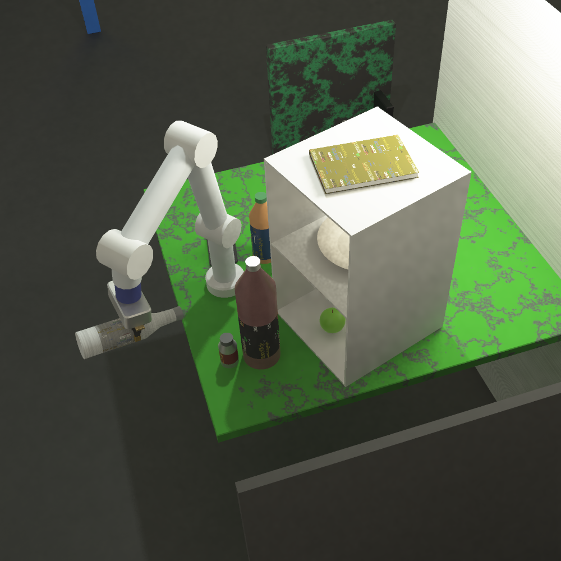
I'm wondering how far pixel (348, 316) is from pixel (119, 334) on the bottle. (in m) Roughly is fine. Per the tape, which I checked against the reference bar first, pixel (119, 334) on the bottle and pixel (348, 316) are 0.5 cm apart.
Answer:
I think there's been a mix-up: it looks like 0.5 metres, not 0.5 cm.
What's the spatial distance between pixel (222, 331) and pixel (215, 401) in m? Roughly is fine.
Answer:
~0.2 metres.
